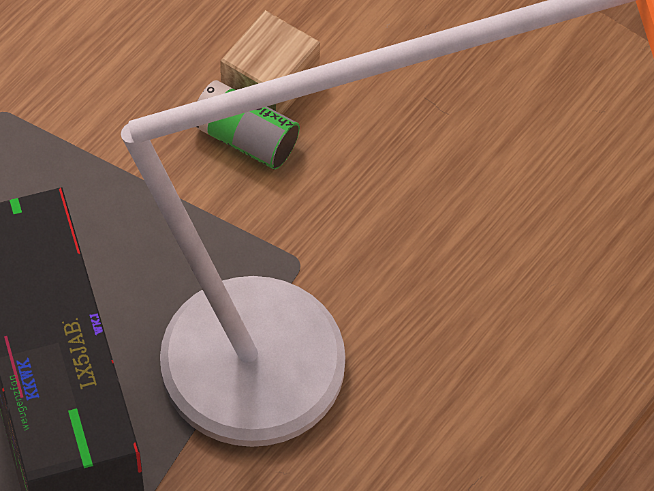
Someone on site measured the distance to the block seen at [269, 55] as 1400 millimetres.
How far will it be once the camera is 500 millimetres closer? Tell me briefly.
Going by the figure you gave, it's 900 millimetres.

